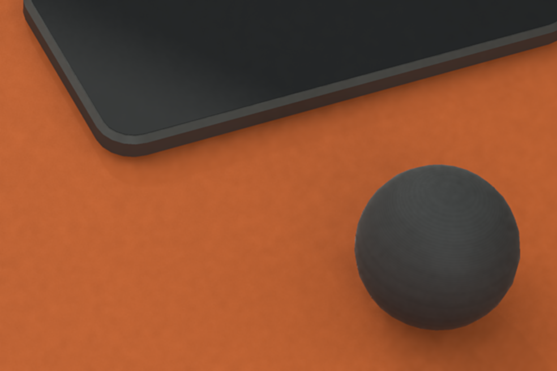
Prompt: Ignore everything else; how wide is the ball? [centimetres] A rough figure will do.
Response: 4

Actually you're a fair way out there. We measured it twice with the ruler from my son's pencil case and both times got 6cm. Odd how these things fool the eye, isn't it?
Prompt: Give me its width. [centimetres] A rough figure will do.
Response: 6

